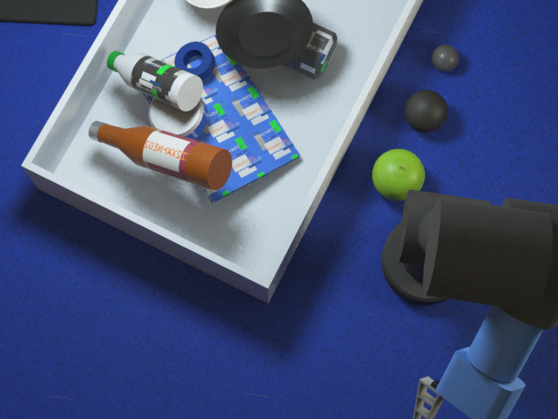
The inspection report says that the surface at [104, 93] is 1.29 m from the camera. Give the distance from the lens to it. 1.29 m.
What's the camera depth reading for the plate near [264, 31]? 1.24 m.
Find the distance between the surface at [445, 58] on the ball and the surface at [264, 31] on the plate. 0.21 m.
